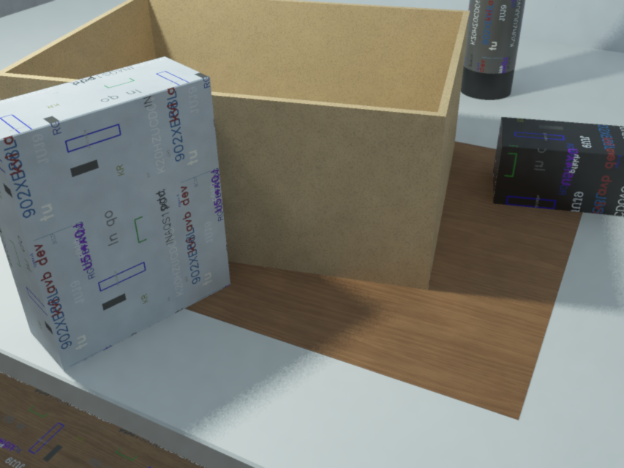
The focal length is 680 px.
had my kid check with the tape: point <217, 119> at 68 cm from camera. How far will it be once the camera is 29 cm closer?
39 cm

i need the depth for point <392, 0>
Roughly 153.2 cm

